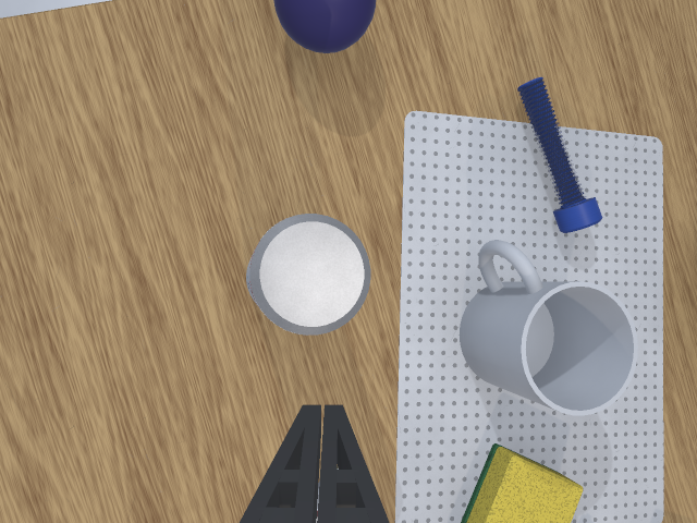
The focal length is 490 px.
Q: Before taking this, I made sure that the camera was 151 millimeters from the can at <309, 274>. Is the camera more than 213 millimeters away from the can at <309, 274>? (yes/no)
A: No
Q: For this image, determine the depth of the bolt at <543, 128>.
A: 264 millimeters
